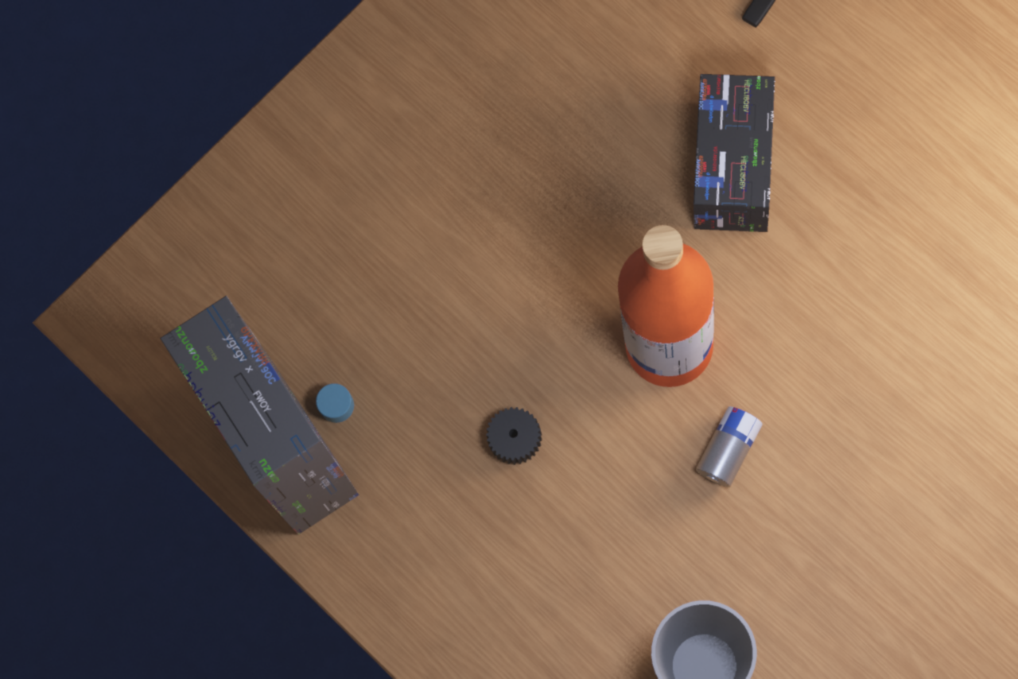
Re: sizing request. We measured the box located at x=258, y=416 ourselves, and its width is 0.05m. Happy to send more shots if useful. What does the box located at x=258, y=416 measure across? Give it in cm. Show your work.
Actual size = 5.0 cm (given)
So the width is 5.0 cm.
